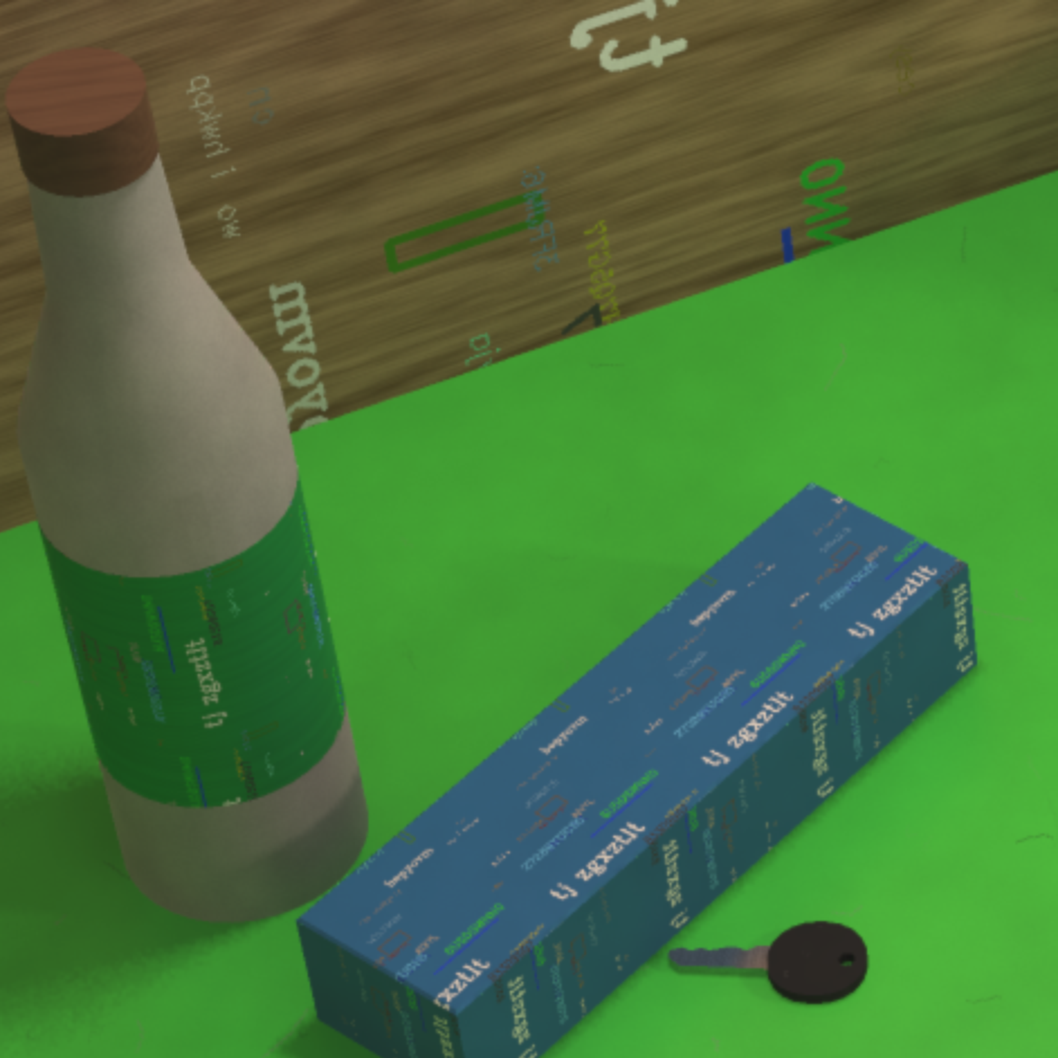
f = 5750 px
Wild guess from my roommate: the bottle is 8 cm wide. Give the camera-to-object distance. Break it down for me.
True span ≈ 5.9 cm
Edge pixels: (36, 515), (293, 451)
Span in pixels = √((293 - 36)² + (515 - 451)²) = 265 px
Distance from the camera = focal length × true span / span in pixels = 5750 × 5.9 / 265 = 128.0 cm
